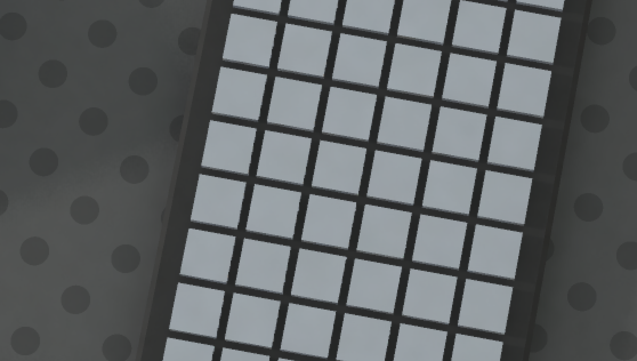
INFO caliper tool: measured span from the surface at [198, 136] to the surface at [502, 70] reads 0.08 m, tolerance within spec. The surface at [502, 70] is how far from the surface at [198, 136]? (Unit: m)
0.08 m
